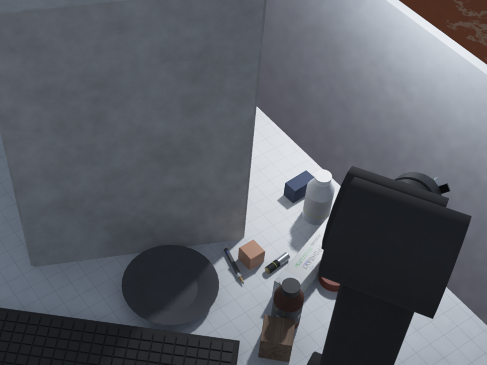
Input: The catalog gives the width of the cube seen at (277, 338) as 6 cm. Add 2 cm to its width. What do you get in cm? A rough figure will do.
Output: 8 cm
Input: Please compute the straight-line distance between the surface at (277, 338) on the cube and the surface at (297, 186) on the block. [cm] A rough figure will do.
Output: 40 cm
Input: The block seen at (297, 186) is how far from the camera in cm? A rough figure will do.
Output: 186 cm
